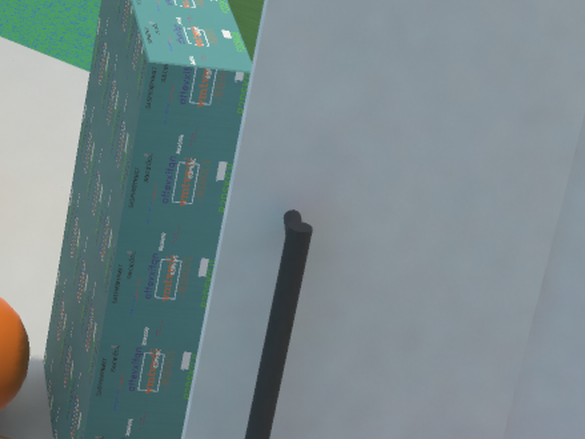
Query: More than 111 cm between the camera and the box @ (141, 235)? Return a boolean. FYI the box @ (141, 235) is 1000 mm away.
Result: false
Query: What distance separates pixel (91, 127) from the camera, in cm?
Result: 111.9
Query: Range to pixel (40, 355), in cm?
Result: 122.7
